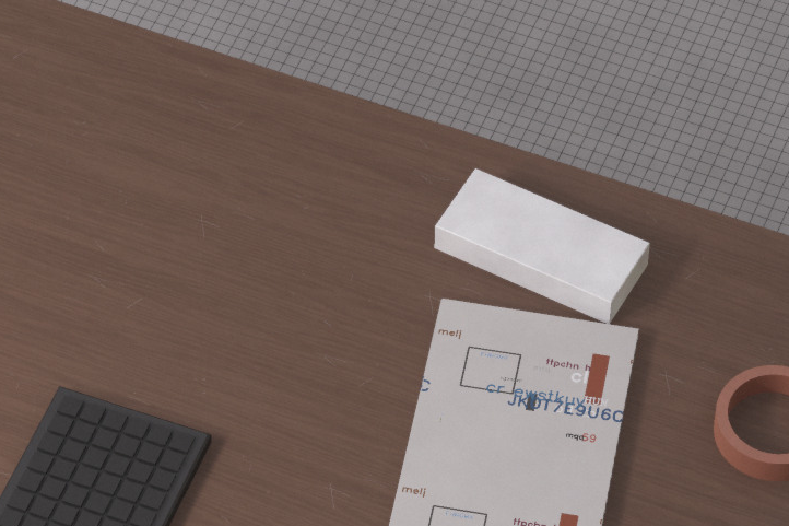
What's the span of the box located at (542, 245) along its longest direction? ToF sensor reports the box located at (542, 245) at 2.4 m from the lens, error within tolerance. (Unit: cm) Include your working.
Depth = 240.0 cm (as stated)
Edge pixels: (450, 205), (633, 285)
Apparent span = sqrt((633 - 450)**2 + (285 - 205)**2) = 200 px
Focal length ~ 3480 px
True span = depth * apparent span / focal length = 240.0 * 200 / 3480 = 13.8 cm
